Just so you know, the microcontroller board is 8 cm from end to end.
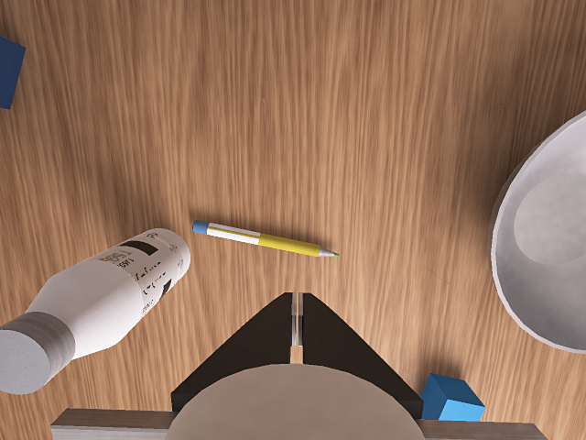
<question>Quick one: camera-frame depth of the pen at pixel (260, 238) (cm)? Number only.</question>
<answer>21.8</answer>
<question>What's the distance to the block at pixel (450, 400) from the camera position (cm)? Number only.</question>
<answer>22.8</answer>
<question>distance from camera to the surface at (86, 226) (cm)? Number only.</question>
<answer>22.6</answer>
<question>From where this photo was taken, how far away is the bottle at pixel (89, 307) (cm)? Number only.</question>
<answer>12.9</answer>
